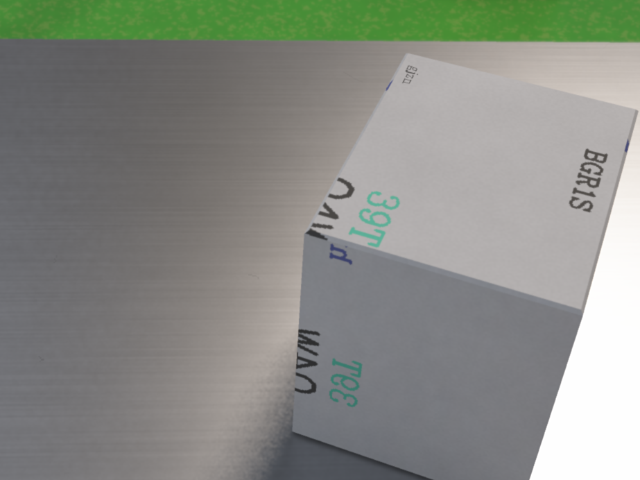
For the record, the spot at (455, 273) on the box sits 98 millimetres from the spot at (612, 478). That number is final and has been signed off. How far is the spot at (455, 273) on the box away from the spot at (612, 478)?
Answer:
98 millimetres
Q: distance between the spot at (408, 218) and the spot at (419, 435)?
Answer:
66 millimetres
